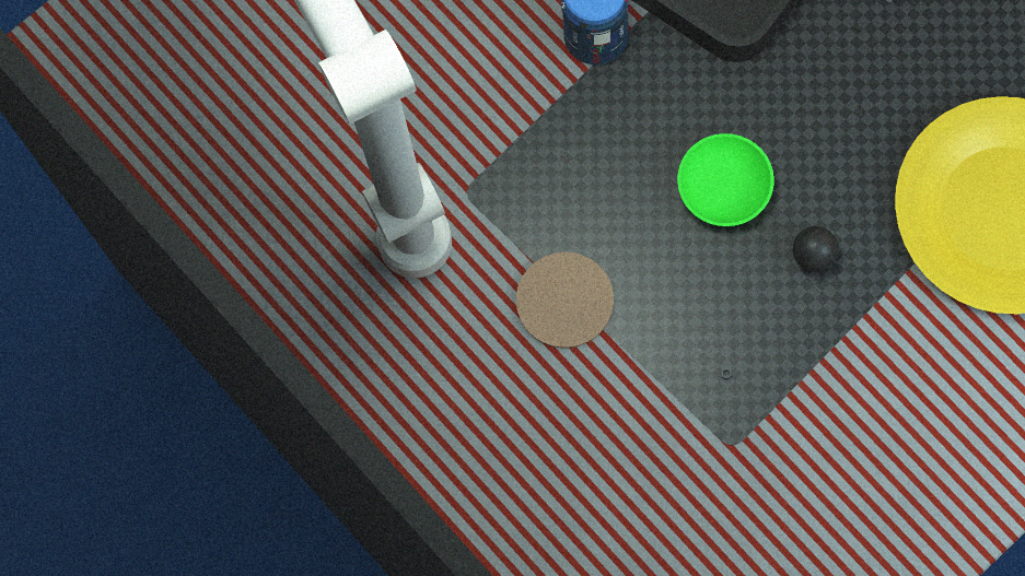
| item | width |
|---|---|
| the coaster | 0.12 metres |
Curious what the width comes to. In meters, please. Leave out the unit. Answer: 0.12
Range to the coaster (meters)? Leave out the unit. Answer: 3.35
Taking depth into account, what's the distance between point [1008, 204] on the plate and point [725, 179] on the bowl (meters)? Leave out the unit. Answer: 0.36
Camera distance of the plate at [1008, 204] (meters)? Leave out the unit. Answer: 3.39
